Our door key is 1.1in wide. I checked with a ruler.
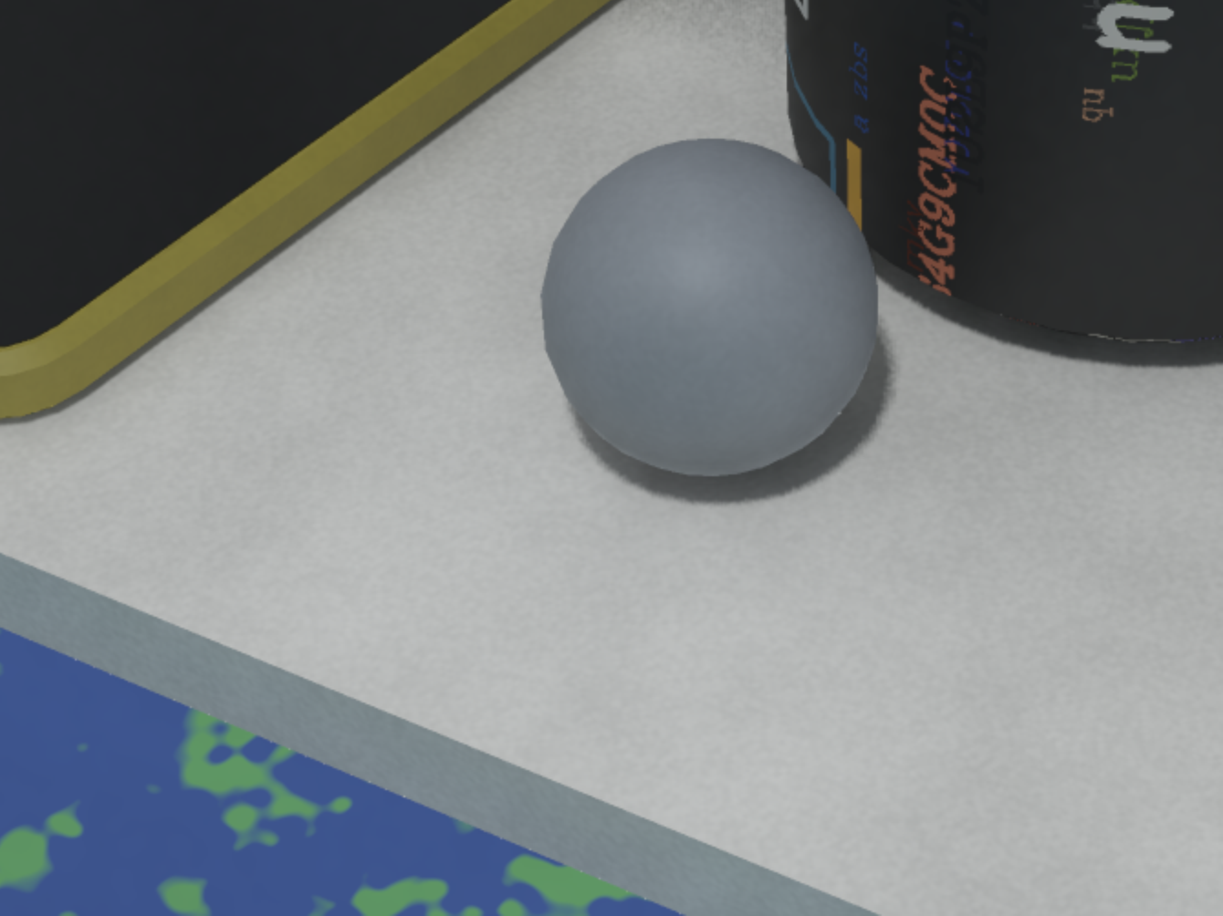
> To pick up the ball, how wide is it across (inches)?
1.1in.
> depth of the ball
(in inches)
10.8in.
